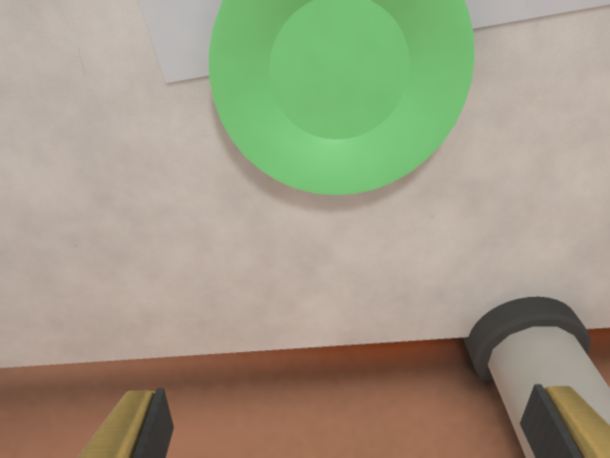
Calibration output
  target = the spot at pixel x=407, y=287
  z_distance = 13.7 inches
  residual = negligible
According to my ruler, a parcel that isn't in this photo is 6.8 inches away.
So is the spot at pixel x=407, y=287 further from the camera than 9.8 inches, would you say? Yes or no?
Yes
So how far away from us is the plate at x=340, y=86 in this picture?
10.2 inches
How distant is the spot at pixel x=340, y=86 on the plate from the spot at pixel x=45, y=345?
12.9 inches
